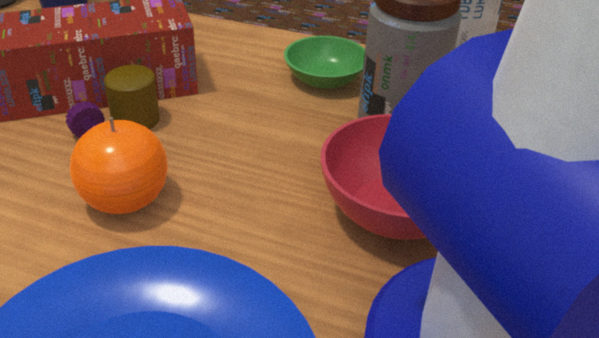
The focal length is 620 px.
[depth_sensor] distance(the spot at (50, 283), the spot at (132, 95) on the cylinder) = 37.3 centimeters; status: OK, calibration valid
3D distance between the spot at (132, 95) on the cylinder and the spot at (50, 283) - 37.3 centimeters
